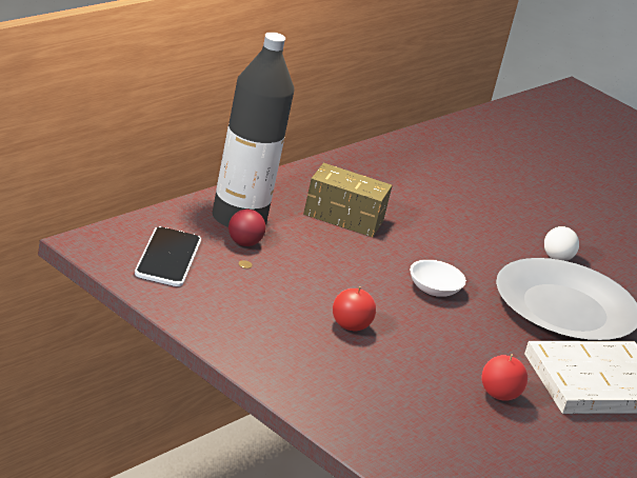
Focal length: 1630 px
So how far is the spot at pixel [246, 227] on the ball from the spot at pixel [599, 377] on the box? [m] 0.6
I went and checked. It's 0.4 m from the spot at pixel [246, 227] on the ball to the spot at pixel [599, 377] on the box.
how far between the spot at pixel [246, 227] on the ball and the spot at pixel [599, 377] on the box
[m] 0.4
